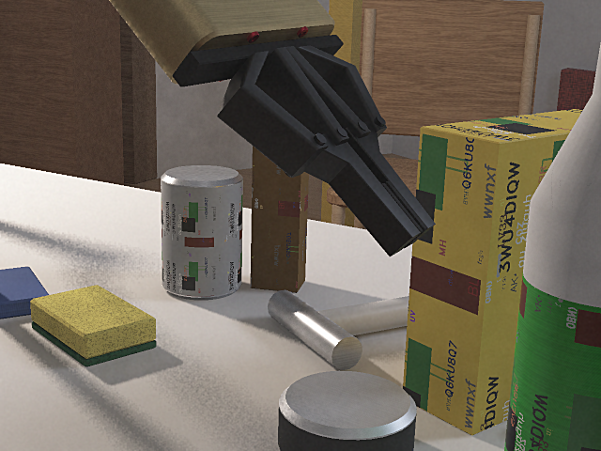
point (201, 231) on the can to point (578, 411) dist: 17.3 inches
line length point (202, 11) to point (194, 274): 19.6 inches
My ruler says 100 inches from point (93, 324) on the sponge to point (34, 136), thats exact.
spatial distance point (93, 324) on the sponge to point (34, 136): 100 inches
